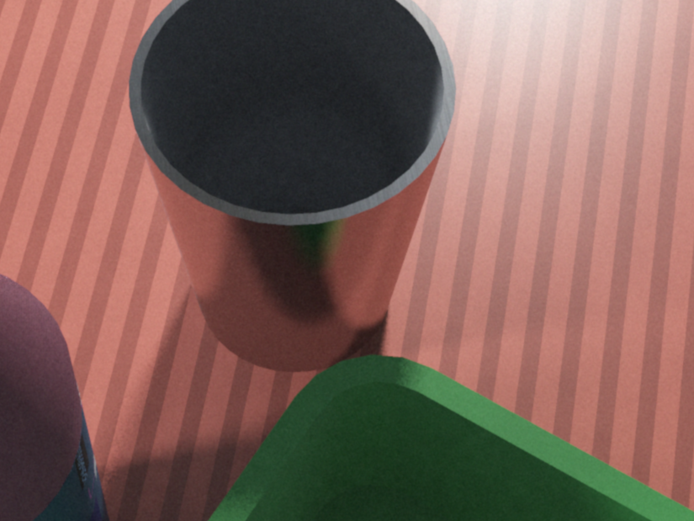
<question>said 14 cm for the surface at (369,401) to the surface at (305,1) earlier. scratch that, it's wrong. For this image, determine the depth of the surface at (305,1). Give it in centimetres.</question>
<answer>48.6</answer>
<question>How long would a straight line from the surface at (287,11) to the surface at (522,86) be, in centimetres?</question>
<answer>11.8</answer>
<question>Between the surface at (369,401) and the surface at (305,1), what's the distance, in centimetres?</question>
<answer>10.7</answer>
